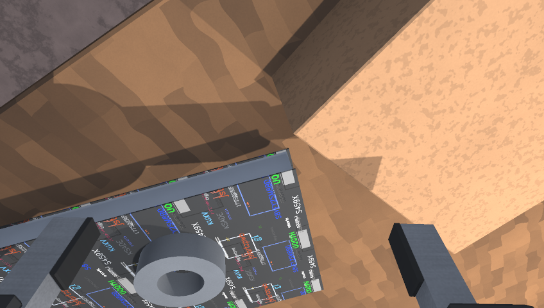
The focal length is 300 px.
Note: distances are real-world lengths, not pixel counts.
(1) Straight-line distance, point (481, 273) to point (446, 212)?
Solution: 262mm
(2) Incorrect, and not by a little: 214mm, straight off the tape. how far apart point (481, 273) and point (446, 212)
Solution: 214mm
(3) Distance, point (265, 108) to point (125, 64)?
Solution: 66mm
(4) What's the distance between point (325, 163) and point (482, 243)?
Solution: 183mm
